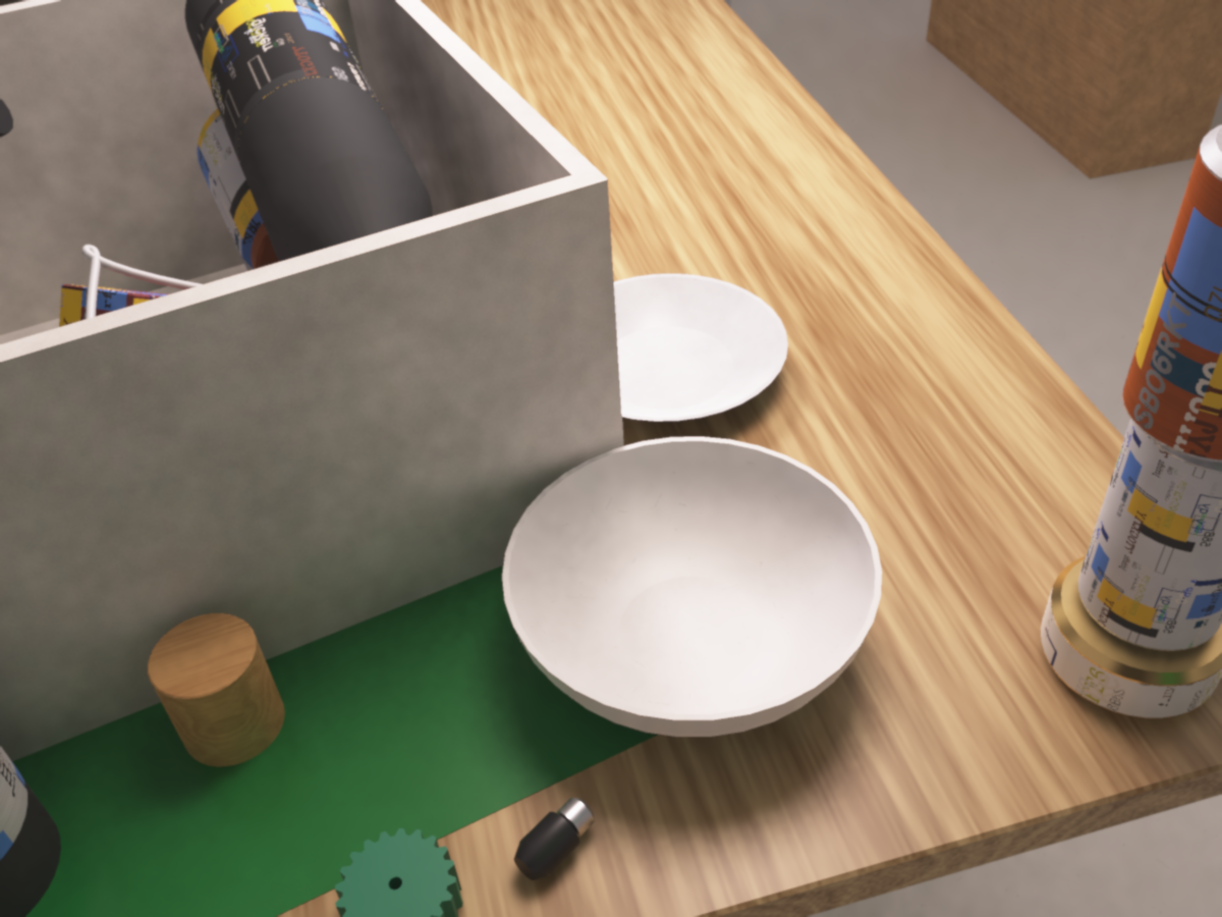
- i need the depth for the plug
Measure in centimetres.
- About 51.2 cm from the camera.
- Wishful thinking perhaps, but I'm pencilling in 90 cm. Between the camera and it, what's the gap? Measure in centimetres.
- About 51.2 cm.
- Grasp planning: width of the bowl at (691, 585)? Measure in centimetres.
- Close to 18.3 cm.
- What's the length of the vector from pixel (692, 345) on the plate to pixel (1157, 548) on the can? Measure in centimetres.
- approx 35.8 cm
